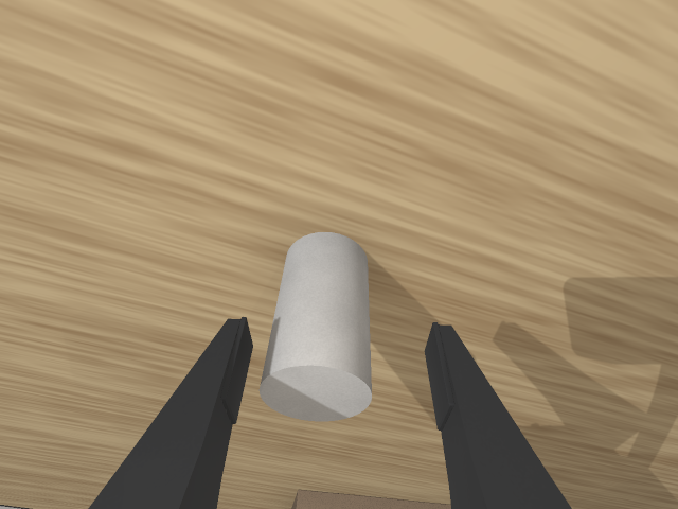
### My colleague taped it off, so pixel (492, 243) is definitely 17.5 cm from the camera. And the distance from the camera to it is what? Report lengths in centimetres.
17.5 cm

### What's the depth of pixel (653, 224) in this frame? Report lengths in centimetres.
16.5 cm

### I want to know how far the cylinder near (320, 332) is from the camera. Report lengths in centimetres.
13.2 cm

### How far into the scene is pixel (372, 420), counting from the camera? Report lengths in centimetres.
30 cm

